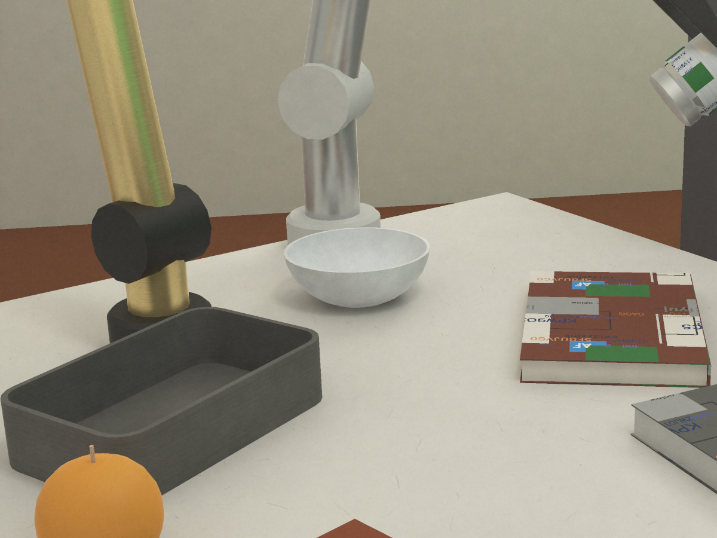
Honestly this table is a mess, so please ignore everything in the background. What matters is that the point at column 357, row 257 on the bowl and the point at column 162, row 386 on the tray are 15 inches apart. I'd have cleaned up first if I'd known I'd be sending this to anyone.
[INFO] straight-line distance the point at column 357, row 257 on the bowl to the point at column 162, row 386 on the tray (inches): 15
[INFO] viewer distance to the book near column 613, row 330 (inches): 53
